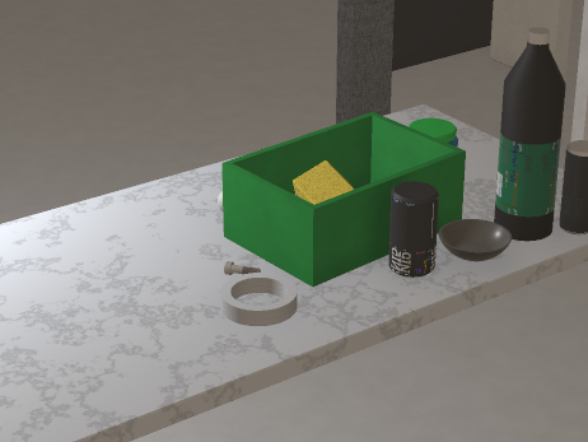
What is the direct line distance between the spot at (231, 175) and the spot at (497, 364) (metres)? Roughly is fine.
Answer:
1.3 metres
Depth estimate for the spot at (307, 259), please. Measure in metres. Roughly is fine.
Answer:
1.9 metres
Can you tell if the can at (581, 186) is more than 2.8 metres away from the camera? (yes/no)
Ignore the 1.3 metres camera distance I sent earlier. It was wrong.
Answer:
no
